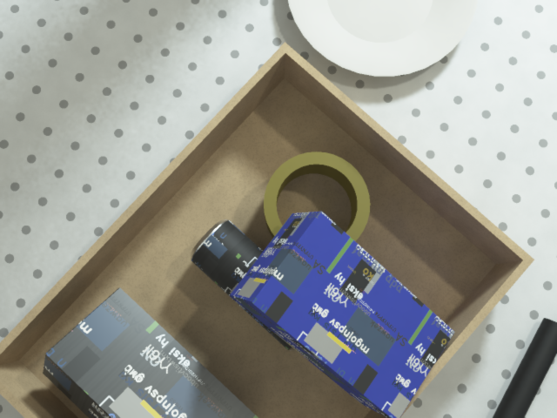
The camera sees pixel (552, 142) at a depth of 26.4in.
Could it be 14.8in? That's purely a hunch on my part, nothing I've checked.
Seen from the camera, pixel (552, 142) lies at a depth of 26.4in.
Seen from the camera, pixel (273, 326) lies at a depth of 21.2in.
